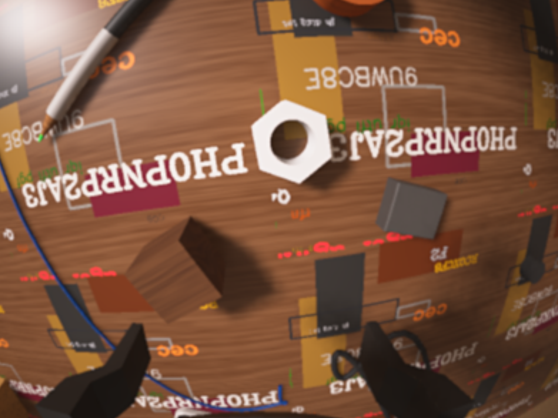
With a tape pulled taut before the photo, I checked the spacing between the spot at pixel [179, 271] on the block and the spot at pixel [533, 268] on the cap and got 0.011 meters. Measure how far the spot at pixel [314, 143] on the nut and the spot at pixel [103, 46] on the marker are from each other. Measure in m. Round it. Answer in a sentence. That's roughly 0.13 meters.
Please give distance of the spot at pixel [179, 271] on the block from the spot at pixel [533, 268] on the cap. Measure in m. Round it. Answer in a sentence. About 0.3 meters, going by the photo. Is 0.011 meters a typo?
